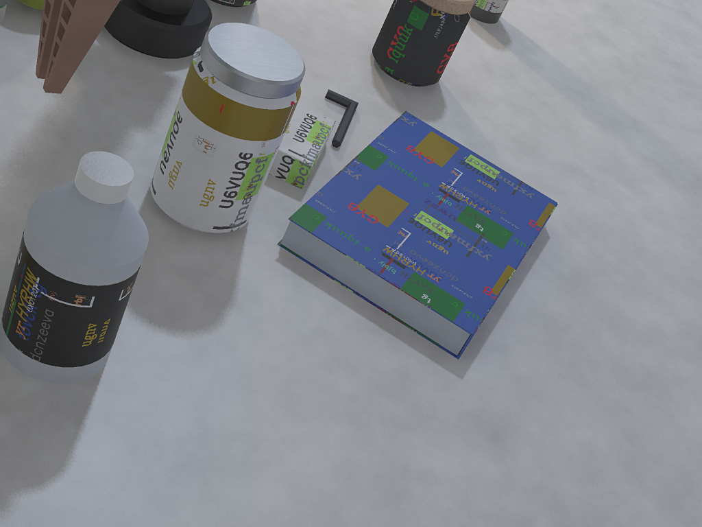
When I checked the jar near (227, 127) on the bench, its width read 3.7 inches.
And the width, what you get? 3.7 inches
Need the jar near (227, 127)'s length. approx. 7.4 inches
